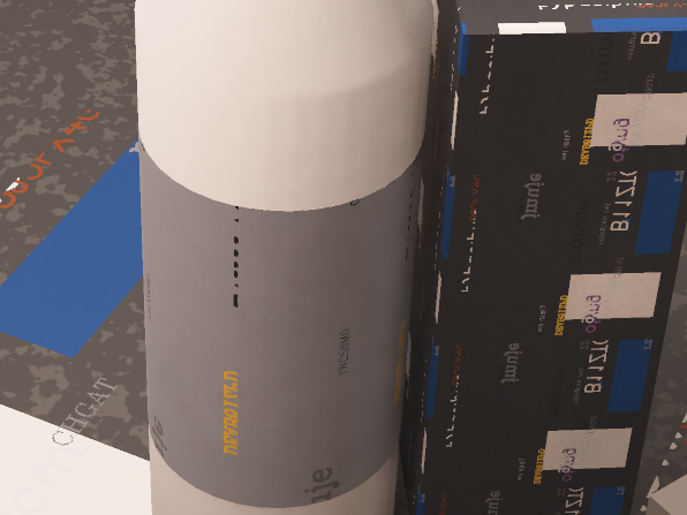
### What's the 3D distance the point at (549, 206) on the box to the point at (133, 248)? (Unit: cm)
23.2 cm

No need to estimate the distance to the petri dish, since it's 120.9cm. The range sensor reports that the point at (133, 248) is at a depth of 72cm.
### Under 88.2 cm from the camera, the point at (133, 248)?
yes

